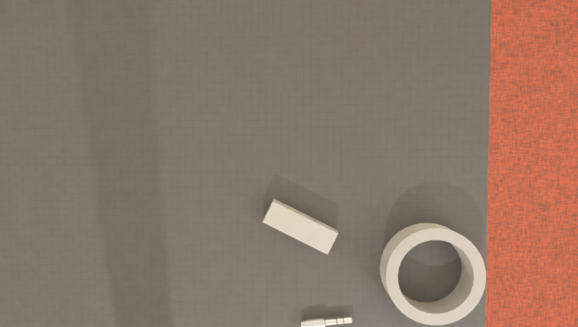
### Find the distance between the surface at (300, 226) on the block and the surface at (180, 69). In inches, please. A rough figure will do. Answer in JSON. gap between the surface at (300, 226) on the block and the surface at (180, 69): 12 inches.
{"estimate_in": 12}

